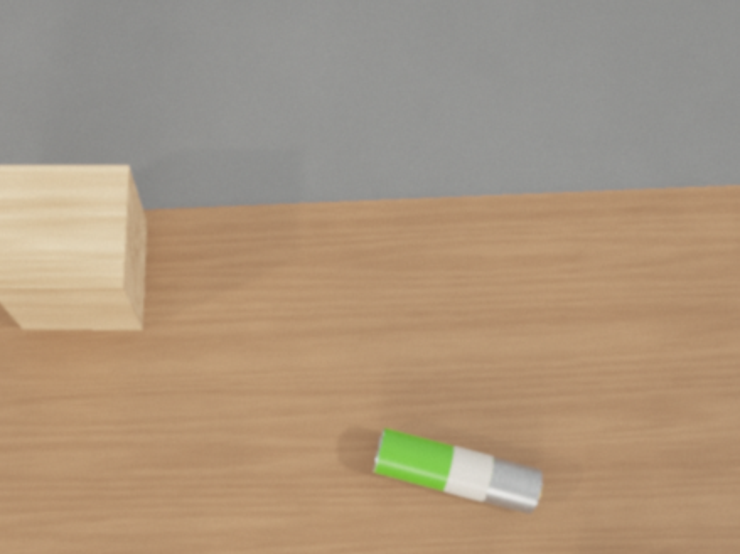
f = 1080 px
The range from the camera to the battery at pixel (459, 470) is 0.332 m.
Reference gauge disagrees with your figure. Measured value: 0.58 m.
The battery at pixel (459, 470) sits 0.58 m from the camera.
